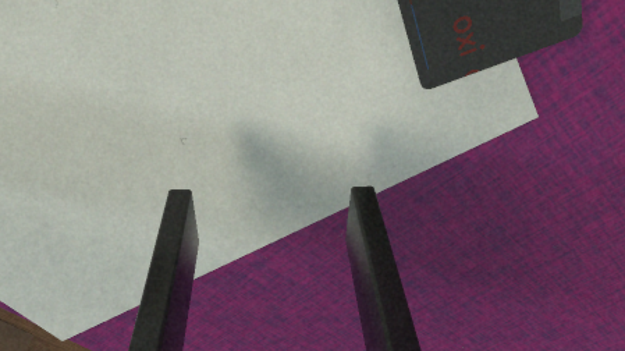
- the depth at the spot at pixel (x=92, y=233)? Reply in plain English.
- Looks like 21.2 centimetres.
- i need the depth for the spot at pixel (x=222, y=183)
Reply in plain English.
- The camera is 19.9 centimetres from the spot at pixel (x=222, y=183).
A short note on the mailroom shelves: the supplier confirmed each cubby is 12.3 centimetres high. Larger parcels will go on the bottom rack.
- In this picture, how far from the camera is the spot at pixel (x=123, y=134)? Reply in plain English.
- About 18.3 centimetres from the camera.
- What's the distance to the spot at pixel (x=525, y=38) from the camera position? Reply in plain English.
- Its depth is about 16.9 centimetres.
